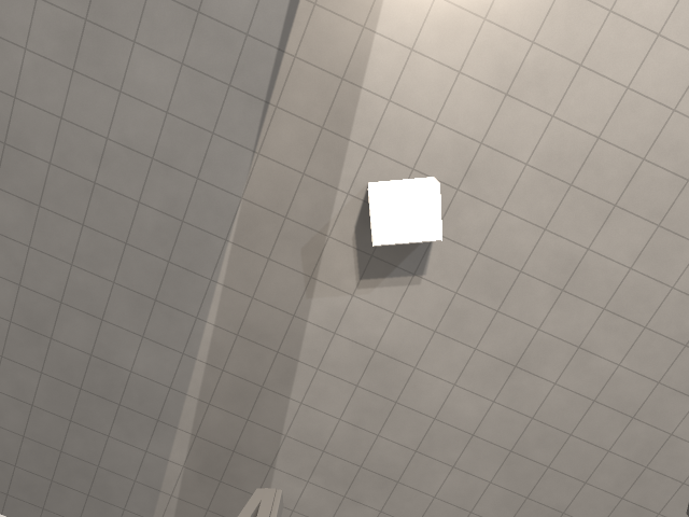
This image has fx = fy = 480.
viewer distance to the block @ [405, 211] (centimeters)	33.4
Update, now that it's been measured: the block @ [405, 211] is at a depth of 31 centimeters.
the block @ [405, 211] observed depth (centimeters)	31
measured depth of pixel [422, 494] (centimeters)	41.5
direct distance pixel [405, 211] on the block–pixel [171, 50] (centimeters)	19.2
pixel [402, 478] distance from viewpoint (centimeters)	41.2
